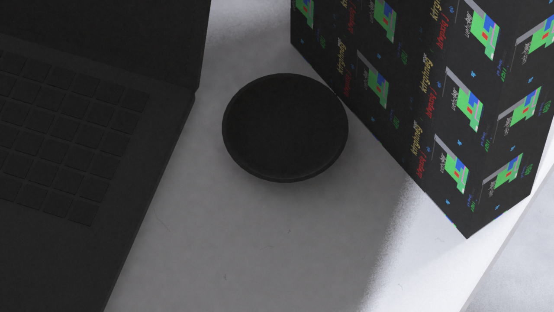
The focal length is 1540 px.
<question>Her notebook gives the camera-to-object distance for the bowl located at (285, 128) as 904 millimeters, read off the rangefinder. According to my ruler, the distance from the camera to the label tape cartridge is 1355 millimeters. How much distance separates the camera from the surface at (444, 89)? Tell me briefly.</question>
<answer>The depth is 784 millimeters.</answer>
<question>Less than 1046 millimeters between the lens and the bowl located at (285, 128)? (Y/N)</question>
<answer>Y</answer>
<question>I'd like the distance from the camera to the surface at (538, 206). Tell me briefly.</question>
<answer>It's 1462 millimeters away.</answer>
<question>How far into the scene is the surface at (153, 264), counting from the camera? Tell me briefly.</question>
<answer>865 millimeters.</answer>
